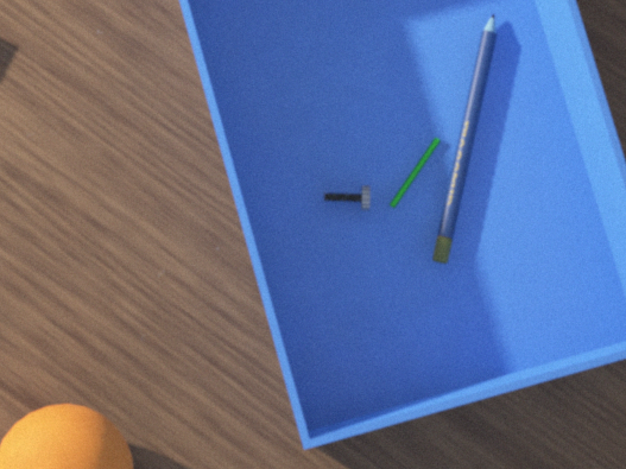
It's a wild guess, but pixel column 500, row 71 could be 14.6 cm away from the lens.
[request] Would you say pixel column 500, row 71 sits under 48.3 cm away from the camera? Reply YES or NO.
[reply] NO
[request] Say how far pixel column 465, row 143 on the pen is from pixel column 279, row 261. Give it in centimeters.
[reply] ~12.4 cm
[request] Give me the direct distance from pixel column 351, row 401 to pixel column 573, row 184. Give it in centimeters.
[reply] ~17.5 cm
